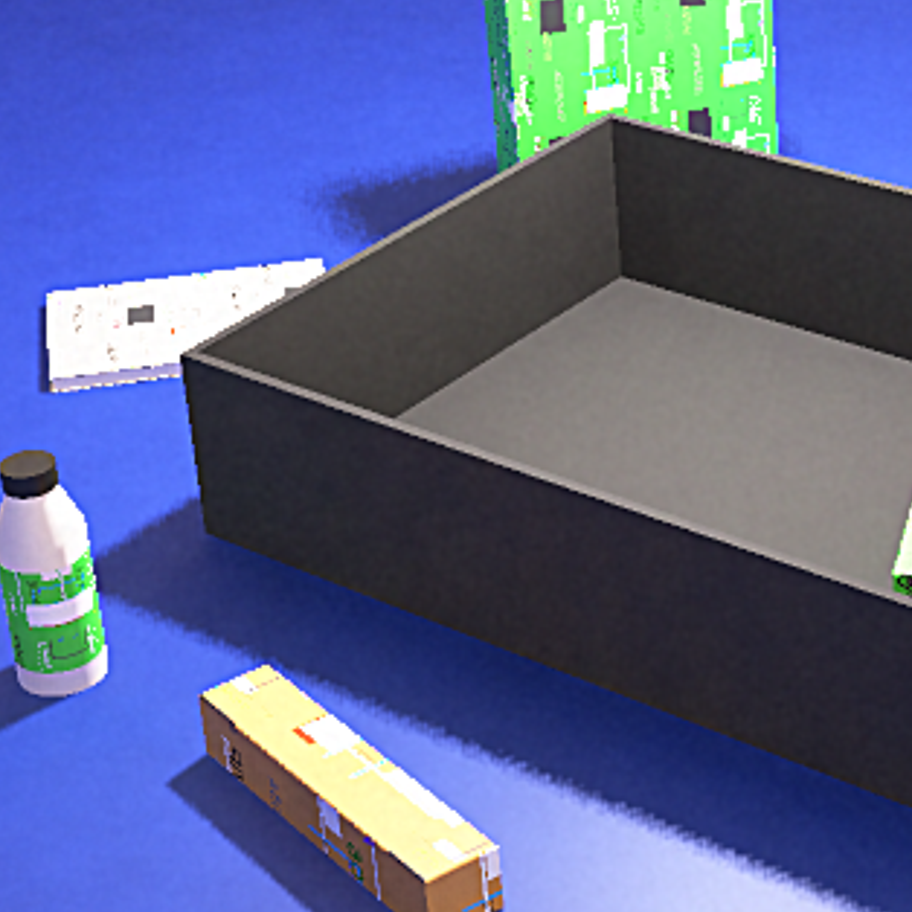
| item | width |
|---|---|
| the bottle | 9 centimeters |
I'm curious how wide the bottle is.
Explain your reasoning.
True size: about 9.0 cm, as given
Answer: 9.0 cm
